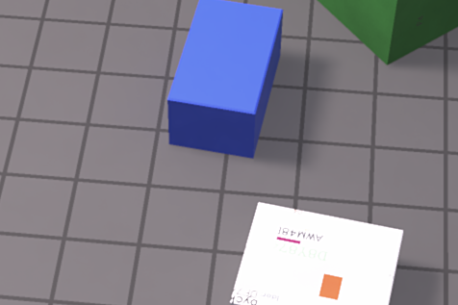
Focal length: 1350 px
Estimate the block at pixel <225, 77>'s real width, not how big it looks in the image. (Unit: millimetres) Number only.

57

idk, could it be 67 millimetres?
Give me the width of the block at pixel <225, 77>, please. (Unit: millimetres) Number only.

57

